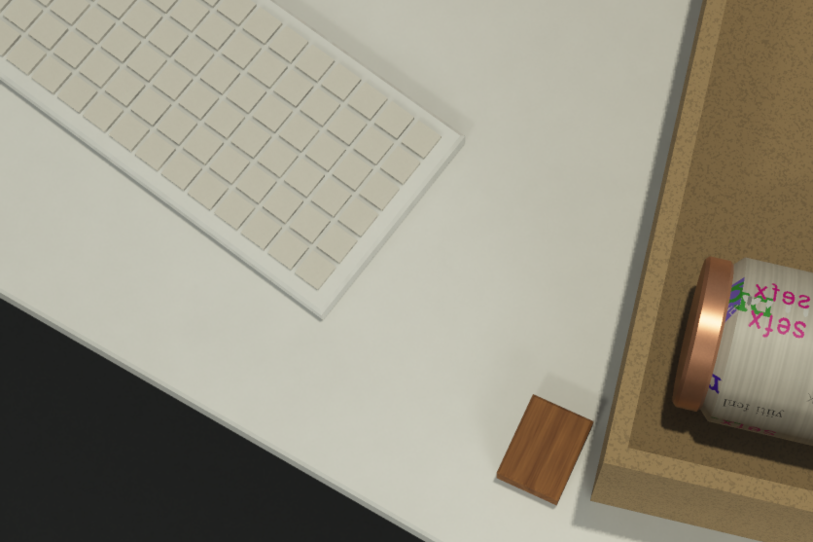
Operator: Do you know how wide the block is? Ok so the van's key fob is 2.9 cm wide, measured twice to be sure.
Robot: 4 cm.
